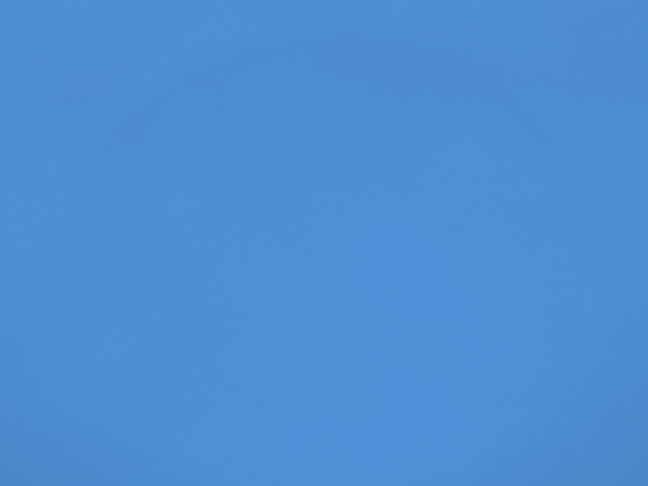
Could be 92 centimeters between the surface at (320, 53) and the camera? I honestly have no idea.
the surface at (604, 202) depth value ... 79.2 centimeters
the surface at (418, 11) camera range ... 81 centimeters
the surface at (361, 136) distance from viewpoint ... 80 centimeters
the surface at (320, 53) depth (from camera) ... 80.7 centimeters
